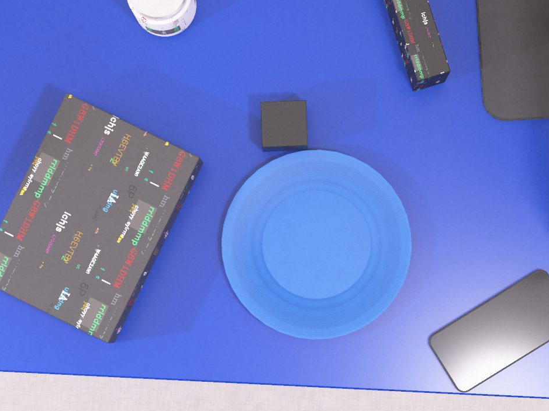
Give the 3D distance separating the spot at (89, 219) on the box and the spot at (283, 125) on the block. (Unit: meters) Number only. 0.24
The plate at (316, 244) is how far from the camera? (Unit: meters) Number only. 1.95
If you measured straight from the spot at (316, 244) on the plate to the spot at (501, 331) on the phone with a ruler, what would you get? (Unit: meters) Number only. 0.23
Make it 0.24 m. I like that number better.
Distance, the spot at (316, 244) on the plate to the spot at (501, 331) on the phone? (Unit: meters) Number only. 0.23
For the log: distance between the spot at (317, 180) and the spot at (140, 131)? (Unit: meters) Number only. 0.21
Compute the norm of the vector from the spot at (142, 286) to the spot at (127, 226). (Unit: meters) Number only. 0.09
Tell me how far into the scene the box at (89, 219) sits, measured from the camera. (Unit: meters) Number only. 1.89
